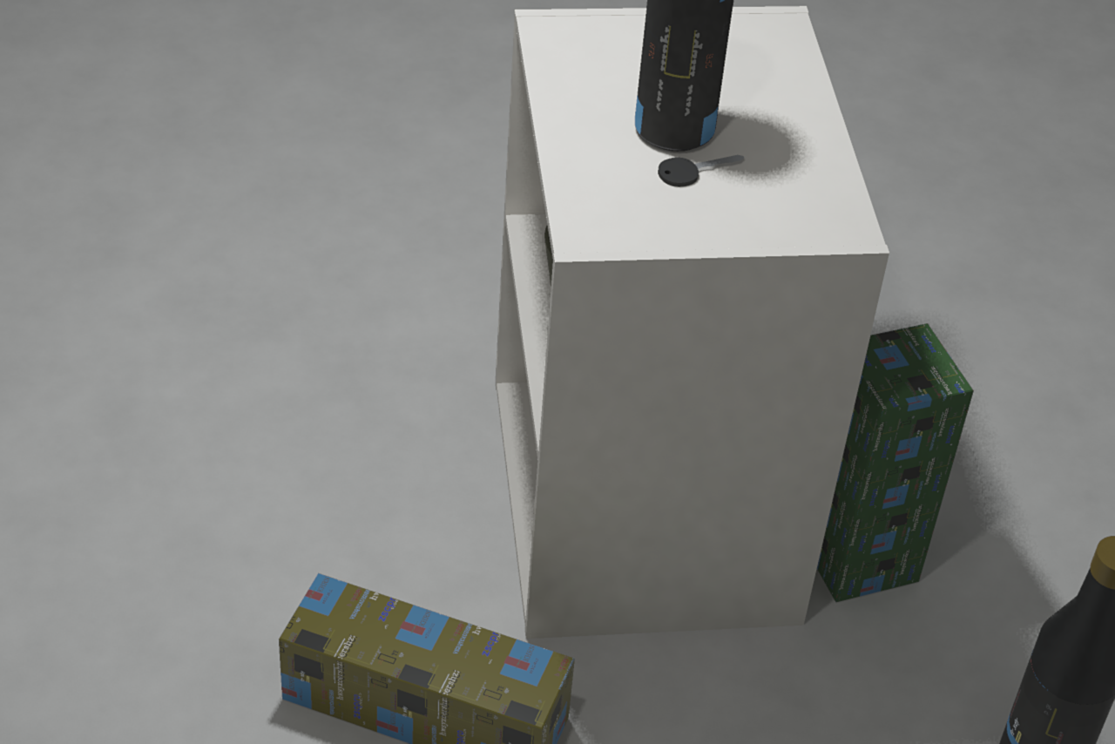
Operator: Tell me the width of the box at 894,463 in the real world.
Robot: Approx. 0.08 m.
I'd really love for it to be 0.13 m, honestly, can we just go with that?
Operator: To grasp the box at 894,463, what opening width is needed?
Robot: Approx. 0.08 m.
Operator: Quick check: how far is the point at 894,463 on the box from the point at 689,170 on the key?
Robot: Approx. 0.28 m.
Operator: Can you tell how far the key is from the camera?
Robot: Approx. 1.29 m.
